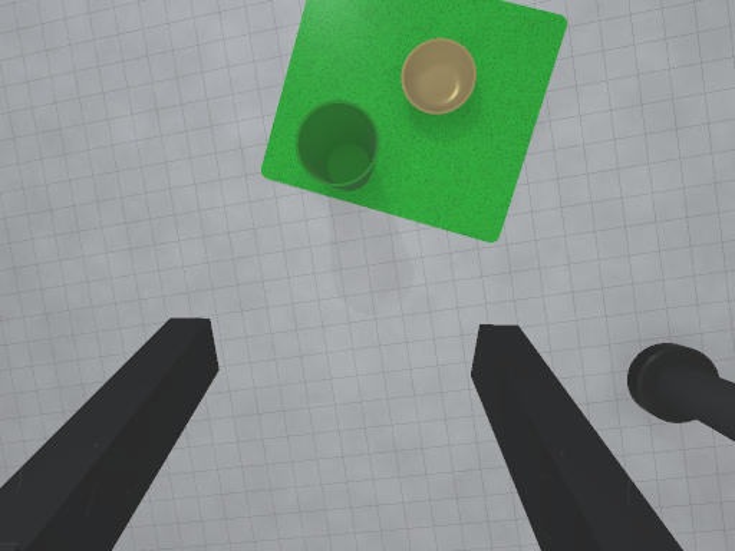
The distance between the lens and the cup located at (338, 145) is 43.7 cm.
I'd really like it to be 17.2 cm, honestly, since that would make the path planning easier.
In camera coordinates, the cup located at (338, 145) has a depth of 43.7 cm.
